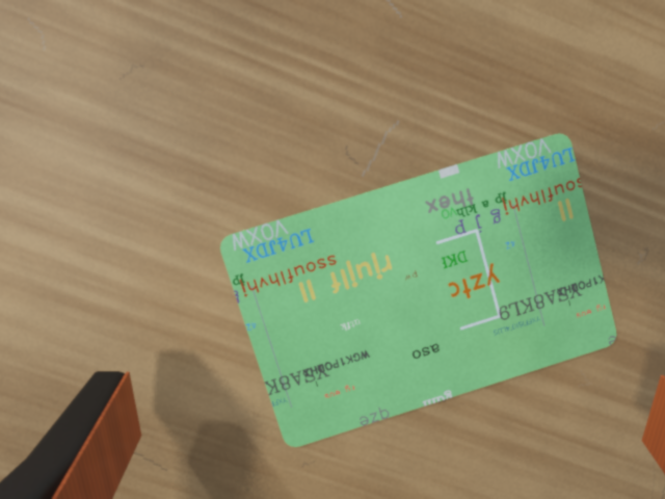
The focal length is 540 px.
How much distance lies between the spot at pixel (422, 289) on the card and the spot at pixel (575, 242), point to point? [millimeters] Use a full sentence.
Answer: The distance from the spot at pixel (422, 289) on the card to the spot at pixel (575, 242) is 39 mm.
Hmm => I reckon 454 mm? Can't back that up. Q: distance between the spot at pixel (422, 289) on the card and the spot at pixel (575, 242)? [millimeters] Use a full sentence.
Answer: The 3D distance between the spot at pixel (422, 289) on the card and the spot at pixel (575, 242) comes to 39 mm.
